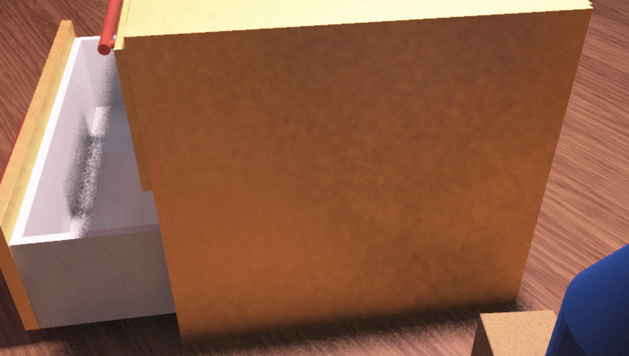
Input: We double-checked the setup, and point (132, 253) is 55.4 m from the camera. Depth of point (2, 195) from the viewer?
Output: Around 54.4 cm
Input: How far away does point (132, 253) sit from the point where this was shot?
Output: That 55.4 m doesn't fit this picture. I'd estimate 55.4 cm.
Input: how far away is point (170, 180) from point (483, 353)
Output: Around 27.9 cm
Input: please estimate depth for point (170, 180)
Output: Around 48.4 cm
